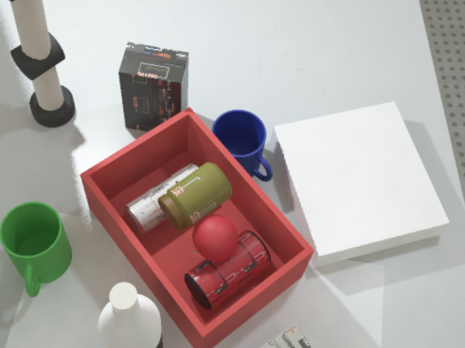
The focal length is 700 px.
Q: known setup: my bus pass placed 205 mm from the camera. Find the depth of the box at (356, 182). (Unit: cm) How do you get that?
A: True size ~ 23.2 cm
Opposite edges: (292, 202), (420, 158)
Size in the image = sqrt((420 - 292)**2 + (202 - 158)**2) = 135 px
Distance from the camera = focal length * true size / size in the image = 700 * 23.2 / 135 = 120.3 cm
